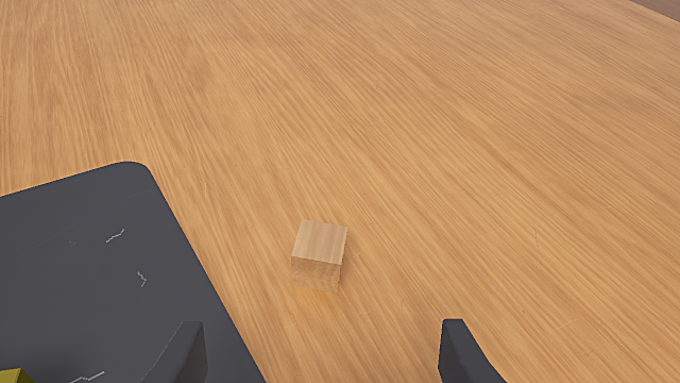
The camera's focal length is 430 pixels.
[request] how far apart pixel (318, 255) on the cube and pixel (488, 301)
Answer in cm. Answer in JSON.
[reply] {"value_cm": 9.1}
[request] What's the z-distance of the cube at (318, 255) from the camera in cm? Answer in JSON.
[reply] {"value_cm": 20.3}
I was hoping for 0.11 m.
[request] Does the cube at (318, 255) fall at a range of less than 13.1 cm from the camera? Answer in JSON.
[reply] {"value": false}
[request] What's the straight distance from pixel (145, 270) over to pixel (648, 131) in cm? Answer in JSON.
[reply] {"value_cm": 38.2}
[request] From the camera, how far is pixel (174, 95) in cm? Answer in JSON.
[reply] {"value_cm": 32.8}
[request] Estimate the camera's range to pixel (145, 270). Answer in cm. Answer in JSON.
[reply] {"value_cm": 21.4}
